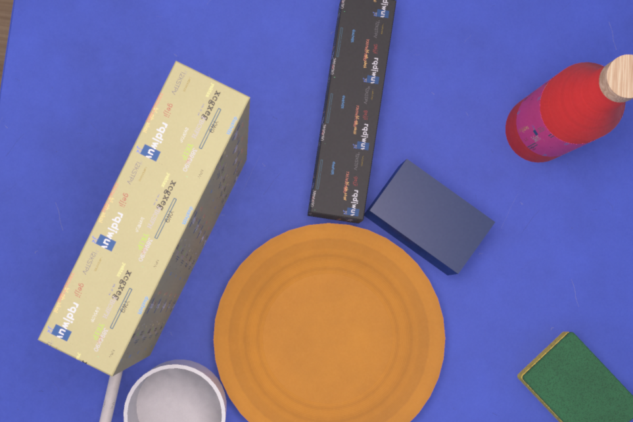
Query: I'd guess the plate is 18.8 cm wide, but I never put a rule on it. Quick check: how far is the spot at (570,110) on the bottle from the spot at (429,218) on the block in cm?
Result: 15.9 cm.
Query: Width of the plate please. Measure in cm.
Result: 20.1 cm.
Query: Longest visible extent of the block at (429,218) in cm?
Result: 9.4 cm.
